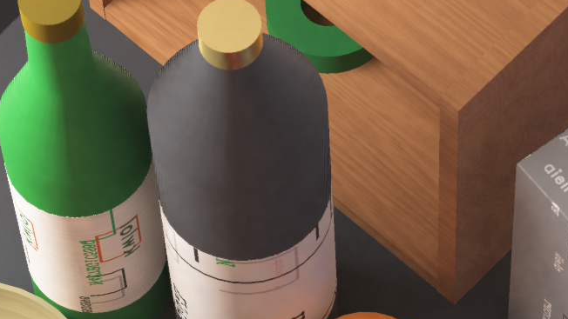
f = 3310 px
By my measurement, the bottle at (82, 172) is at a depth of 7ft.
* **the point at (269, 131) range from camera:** 7ft
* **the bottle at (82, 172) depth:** 7ft
